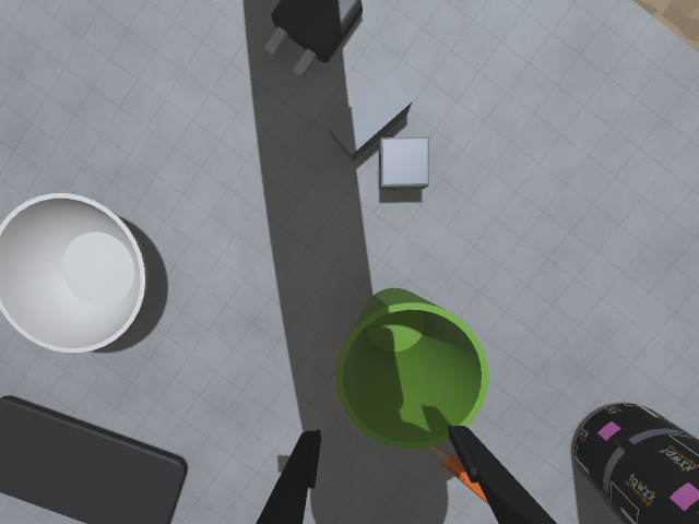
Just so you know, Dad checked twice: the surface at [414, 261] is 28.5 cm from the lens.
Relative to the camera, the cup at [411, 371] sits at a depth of 25.4 cm.
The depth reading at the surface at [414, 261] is 28.5 cm.
